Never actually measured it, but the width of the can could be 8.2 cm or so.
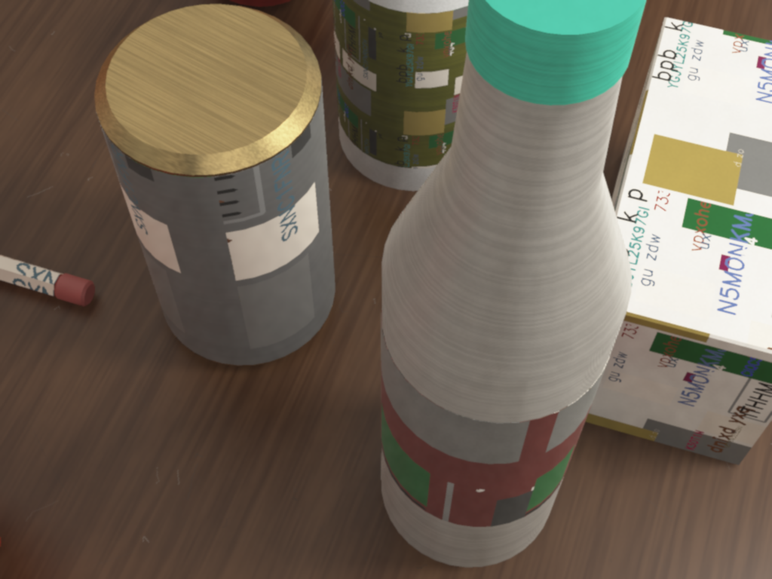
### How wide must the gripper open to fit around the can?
6.4 cm

